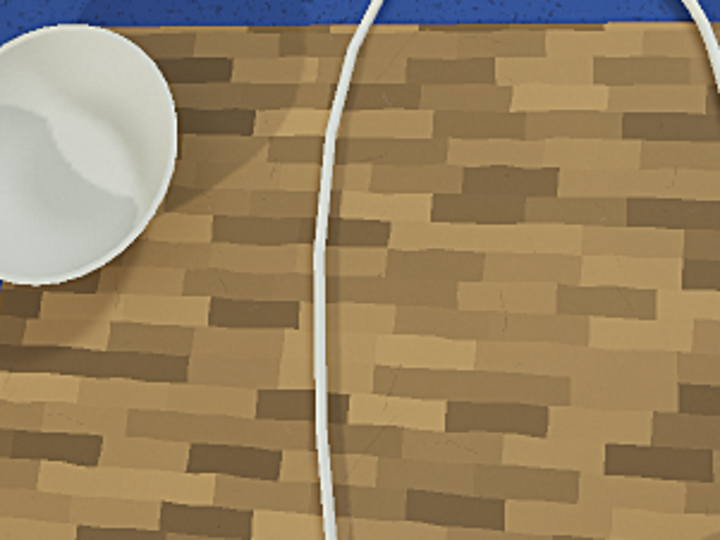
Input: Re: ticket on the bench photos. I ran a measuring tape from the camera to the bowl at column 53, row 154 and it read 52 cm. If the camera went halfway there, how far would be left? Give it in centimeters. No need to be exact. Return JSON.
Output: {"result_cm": 26}
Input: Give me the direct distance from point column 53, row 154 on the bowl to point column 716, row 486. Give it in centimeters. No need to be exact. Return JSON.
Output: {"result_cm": 32}
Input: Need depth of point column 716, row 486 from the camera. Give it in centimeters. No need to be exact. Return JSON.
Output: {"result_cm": 42}
